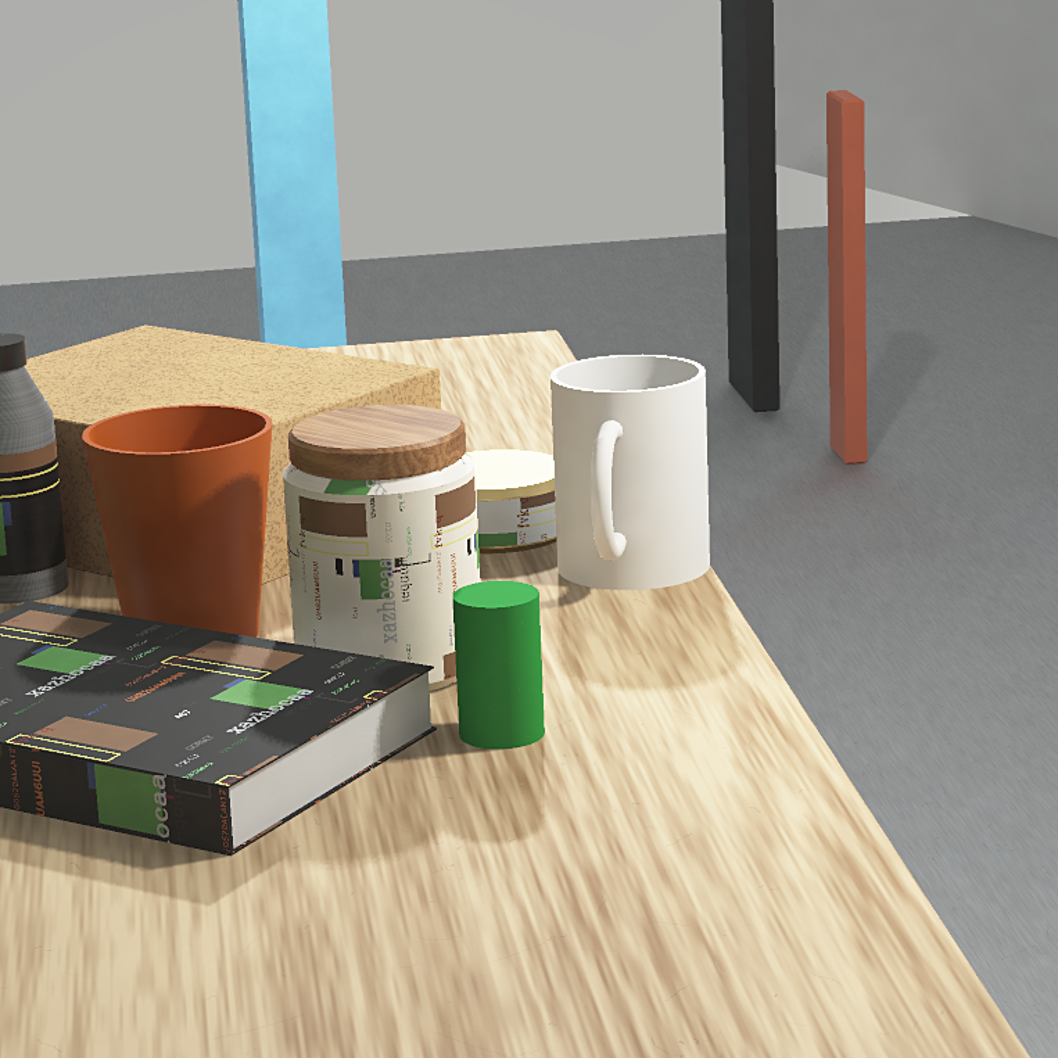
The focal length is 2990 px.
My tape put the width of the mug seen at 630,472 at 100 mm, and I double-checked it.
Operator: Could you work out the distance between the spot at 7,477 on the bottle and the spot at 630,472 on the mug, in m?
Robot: 0.42
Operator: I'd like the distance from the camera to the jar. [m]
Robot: 1.77
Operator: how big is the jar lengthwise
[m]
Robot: 0.16
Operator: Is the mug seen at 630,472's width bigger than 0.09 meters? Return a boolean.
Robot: true
